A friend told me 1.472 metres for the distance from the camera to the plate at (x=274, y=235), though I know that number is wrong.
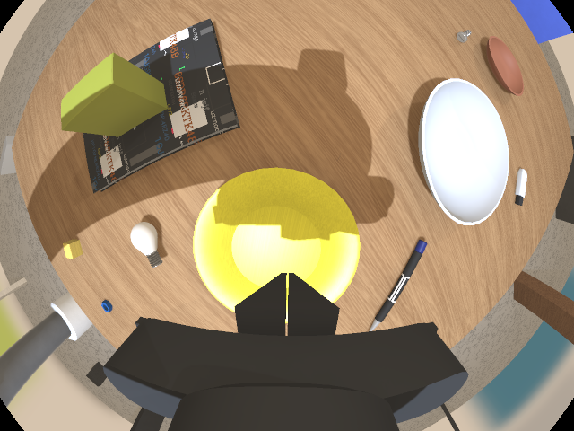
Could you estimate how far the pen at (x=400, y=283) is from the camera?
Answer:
Depth: 0.192 metres.
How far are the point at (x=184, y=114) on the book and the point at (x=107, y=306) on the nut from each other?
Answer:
About 0.274 metres, straight-line.
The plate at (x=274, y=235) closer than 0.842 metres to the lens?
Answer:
yes
